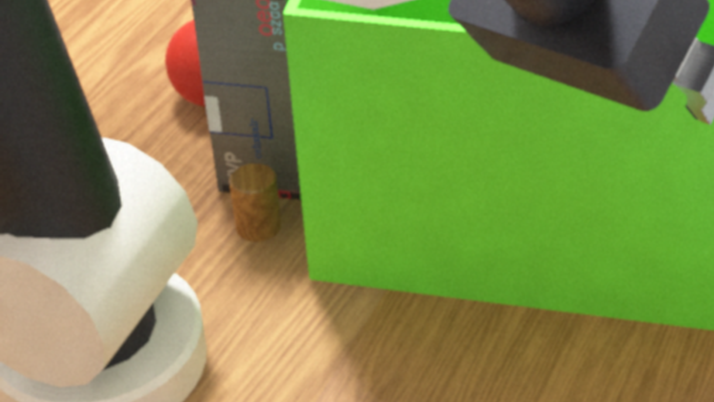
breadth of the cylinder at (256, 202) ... 3 cm.
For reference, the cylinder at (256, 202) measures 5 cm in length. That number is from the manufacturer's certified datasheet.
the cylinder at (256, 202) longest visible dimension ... 5 cm.
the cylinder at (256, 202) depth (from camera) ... 99 cm.
